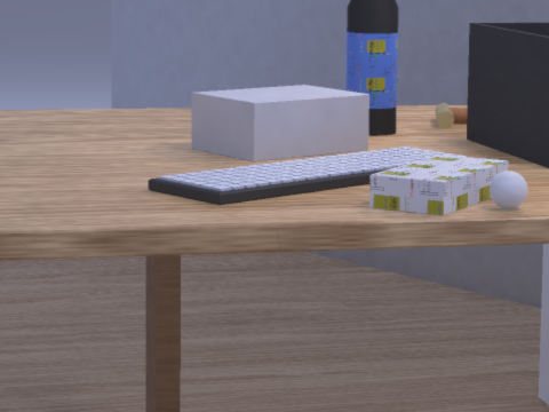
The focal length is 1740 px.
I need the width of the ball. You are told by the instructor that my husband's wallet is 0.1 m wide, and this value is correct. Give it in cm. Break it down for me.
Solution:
Depth ≈ 194.6 cm
Endpoints: (490, 189), (526, 189)
Apparent span = 526 - 490 = 36 px
Real span = depth * apparent span / focal length = 194.6 * 36 / 1740 = 4.0 cm
